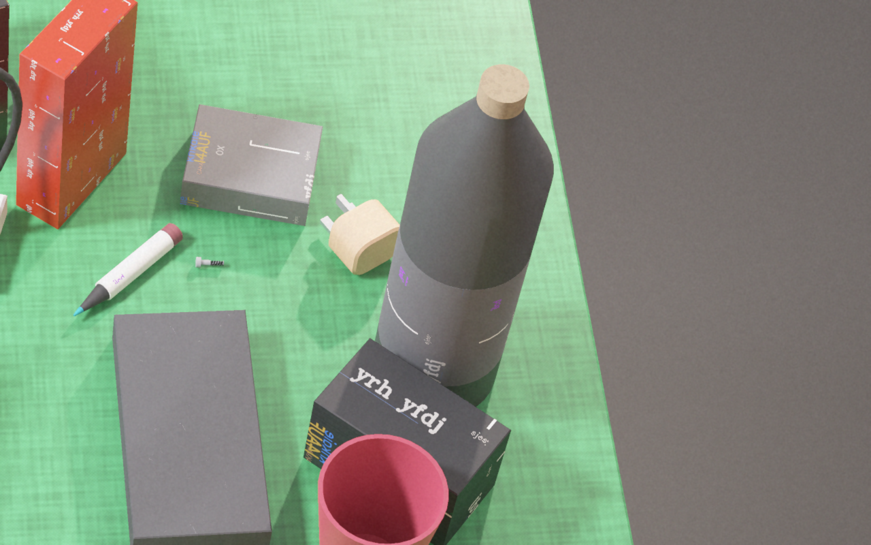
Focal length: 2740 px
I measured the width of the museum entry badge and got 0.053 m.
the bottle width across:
0.09 m
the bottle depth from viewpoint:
1.71 m
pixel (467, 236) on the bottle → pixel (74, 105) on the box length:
0.3 m
